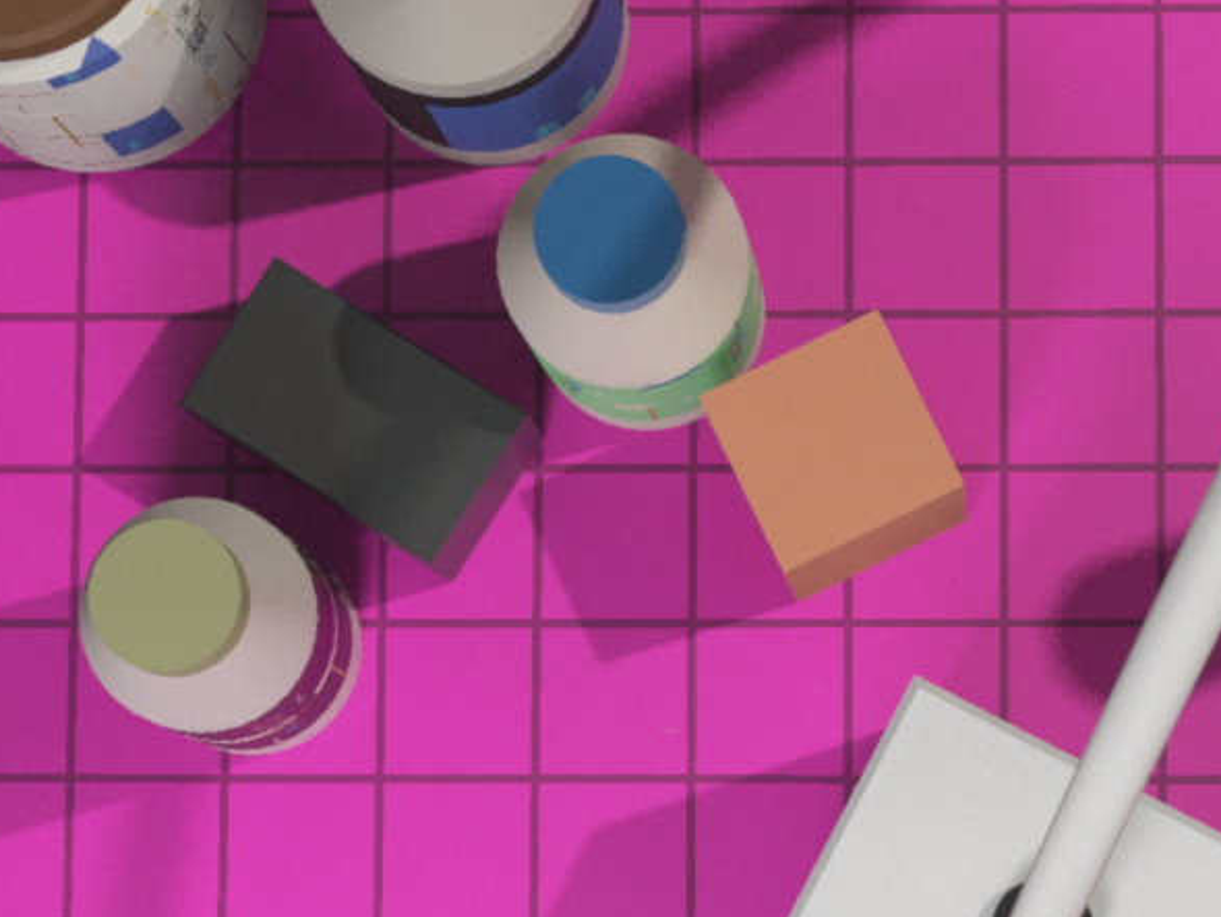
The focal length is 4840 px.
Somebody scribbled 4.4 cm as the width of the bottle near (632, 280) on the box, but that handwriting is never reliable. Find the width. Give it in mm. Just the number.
50
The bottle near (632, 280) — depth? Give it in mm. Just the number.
955
